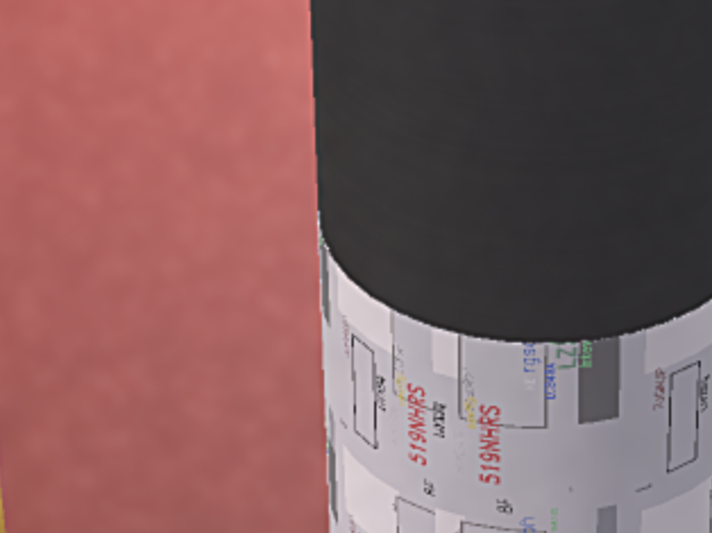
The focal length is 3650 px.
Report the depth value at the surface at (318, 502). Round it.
35 in
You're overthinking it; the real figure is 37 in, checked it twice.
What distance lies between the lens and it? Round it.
37 in
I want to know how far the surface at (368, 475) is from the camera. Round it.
30 in
